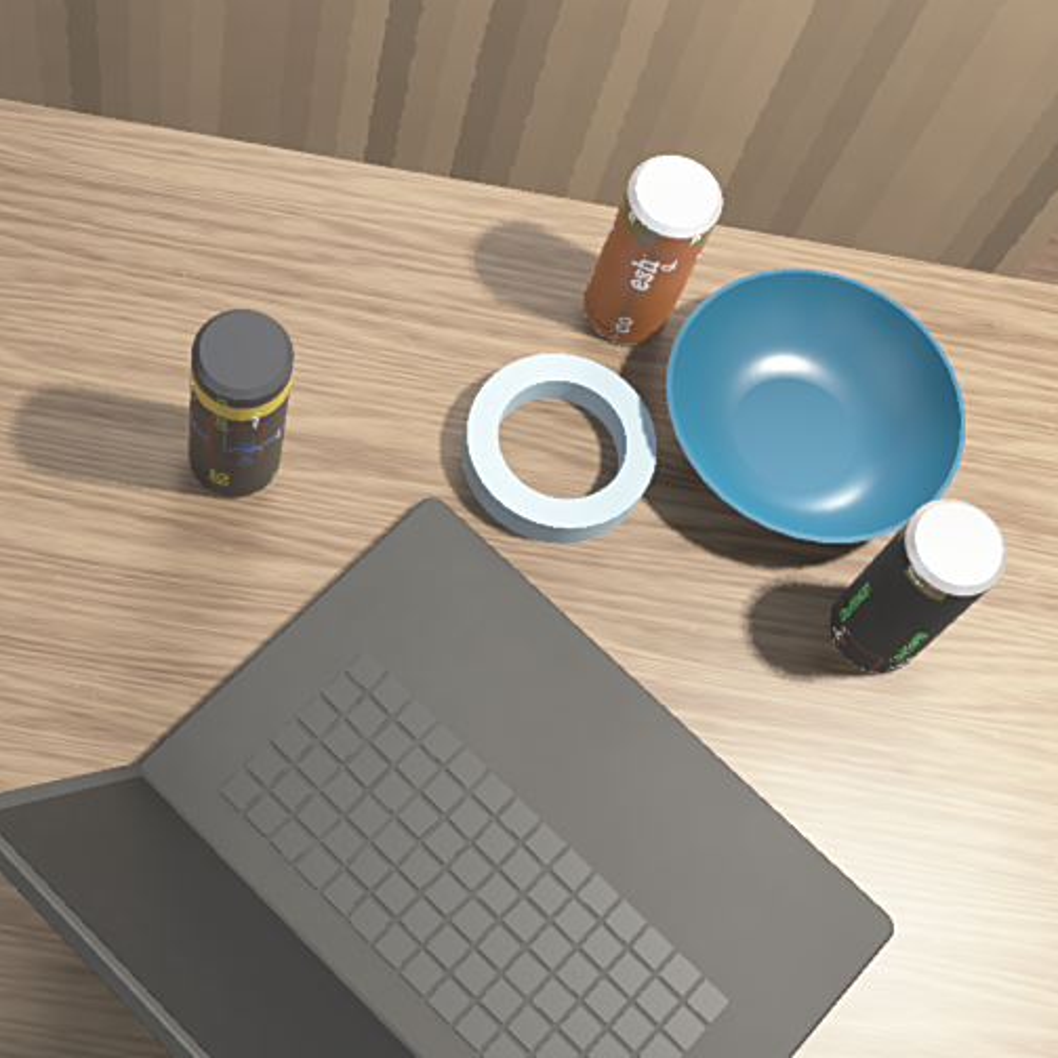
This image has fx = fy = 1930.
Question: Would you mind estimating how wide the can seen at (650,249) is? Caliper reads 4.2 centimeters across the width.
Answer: 4.2 centimeters

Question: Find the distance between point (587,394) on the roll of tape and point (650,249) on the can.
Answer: Roughly 9 centimeters

